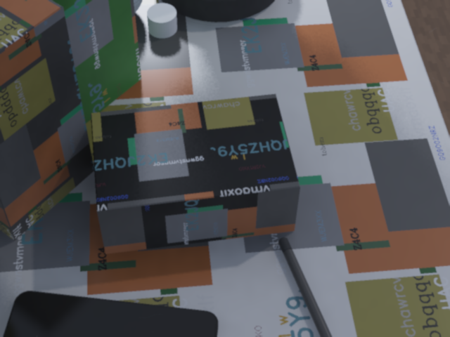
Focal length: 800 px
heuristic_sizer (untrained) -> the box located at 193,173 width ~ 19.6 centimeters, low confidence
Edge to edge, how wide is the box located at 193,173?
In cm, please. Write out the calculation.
Depth ~ 63.9 cm
Edge pixels: (95, 184), (292, 160)
Size in pixels = sqrt((292 - 95)**2 + (184 - 160)**2) = 198 px
Real size = depth * size in pixels / focal length = 63.9 * 198 / 800 = 15.8 cm
